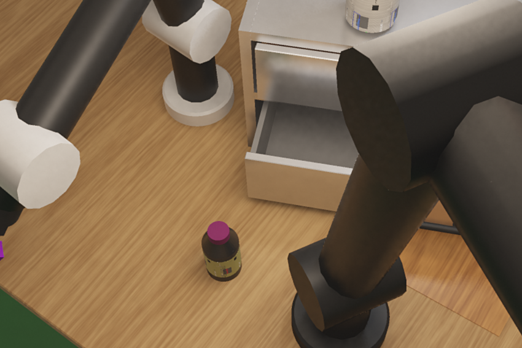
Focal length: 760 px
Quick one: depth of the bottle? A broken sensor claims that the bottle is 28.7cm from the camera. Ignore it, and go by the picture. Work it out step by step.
Real size ≈ 5.1 cm
Edge pixels: (203, 253), (239, 248)
Apparent size = √((239 - 203)² + (253 - 248)²) = 36 px
Depth = focal length × real size / apparent size = 760 × 5.1 / 36 = 107.7 cm
